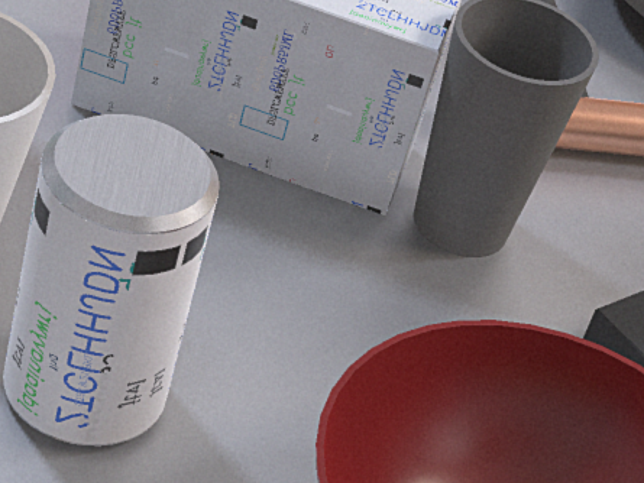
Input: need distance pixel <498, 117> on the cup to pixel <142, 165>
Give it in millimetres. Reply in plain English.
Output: As the crow flies, pixel <498, 117> on the cup to pixel <142, 165> is 198 millimeters.
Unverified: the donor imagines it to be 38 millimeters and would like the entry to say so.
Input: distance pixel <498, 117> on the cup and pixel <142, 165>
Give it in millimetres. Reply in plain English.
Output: The distance from pixel <498, 117> on the cup to pixel <142, 165> is 198 millimeters.
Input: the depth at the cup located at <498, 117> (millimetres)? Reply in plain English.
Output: The distance between the lens and the cup located at <498, 117> is 894 millimeters.
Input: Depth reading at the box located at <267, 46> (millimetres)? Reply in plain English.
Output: The box located at <267, 46> is at a depth of 924 millimeters.
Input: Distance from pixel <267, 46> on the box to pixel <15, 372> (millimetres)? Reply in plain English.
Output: Taking depth into account, pixel <267, 46> on the box and pixel <15, 372> are 205 millimeters apart.
